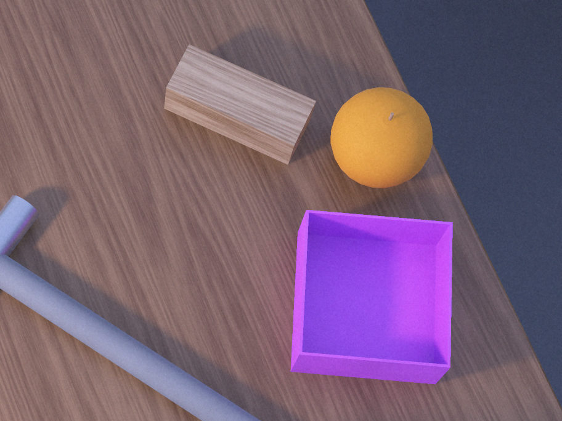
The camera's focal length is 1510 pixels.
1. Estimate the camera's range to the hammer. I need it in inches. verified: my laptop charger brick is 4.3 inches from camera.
45.4 inches
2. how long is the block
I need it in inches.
4.5 inches
